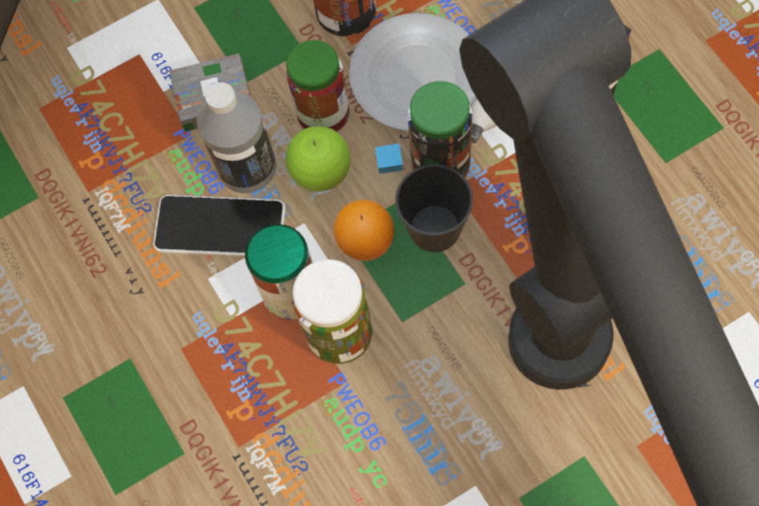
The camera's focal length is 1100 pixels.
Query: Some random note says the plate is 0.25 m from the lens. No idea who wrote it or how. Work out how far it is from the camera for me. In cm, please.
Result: 132.8
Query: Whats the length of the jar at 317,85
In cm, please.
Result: 10
